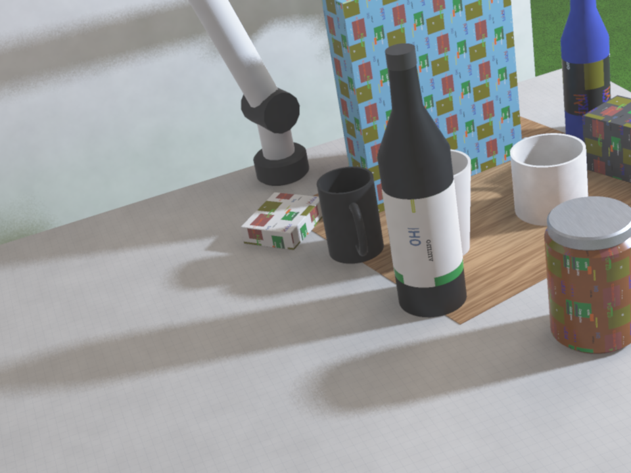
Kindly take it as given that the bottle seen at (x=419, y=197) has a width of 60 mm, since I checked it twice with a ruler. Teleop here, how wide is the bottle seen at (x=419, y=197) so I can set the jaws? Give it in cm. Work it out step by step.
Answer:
True size ~ 6.0 cm, as given
There's nothing to calculate: the width is 6.0 cm.
